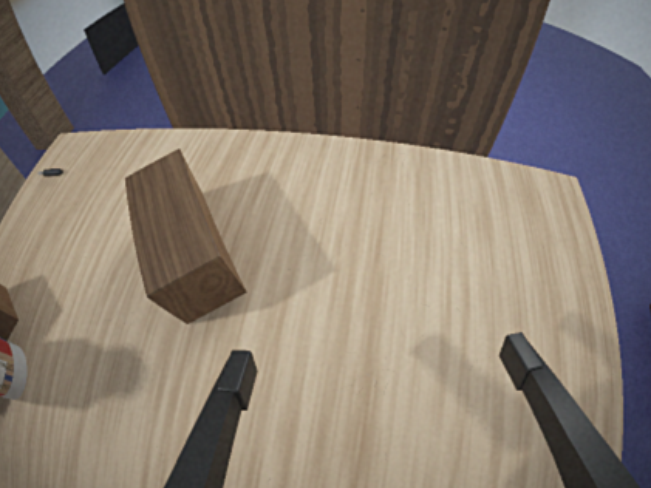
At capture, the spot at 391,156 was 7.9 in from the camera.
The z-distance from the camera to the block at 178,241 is 4.9 in.
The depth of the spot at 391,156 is 7.9 in.
